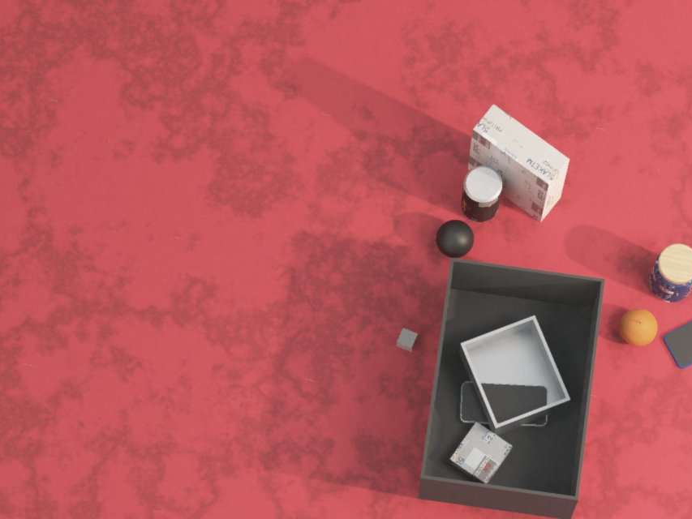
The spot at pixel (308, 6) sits 4.8 metres from the camera.
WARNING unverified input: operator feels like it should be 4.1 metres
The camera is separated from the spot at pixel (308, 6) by 4.8 metres.
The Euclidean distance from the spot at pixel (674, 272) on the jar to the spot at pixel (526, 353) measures 0.3 metres.
